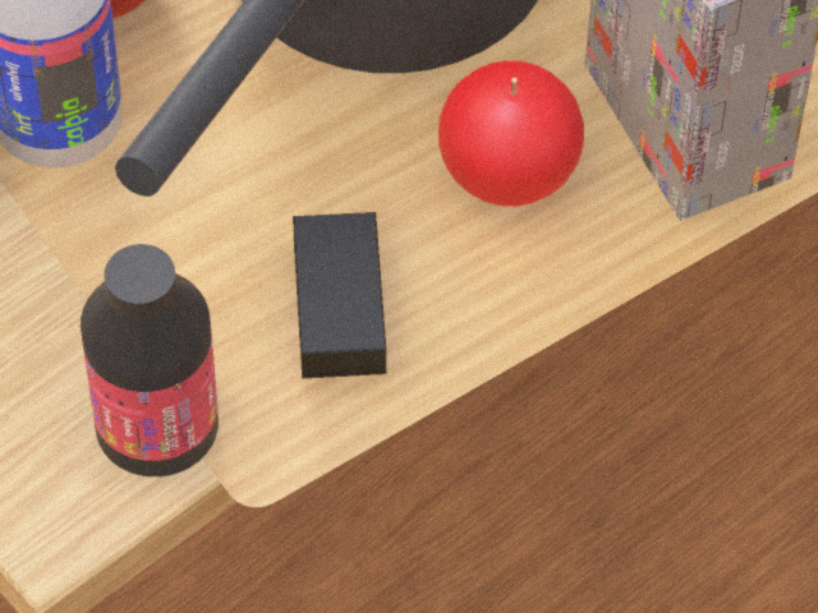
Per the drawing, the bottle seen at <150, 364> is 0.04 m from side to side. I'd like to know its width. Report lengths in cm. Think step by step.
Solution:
Actual size = 4.0 cm (as stated)
So the width is 4.0 cm.
